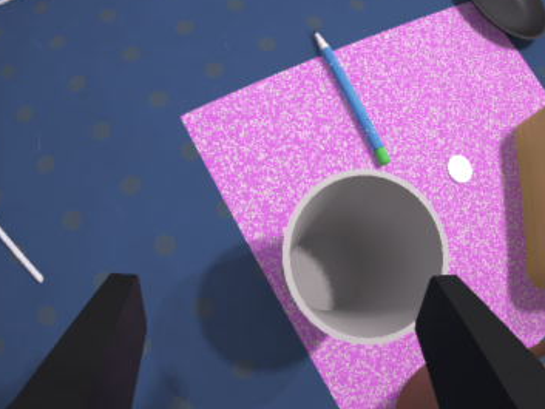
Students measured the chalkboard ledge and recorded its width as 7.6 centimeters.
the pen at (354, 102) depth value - 28.2 centimeters.
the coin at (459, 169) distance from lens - 28.7 centimeters.
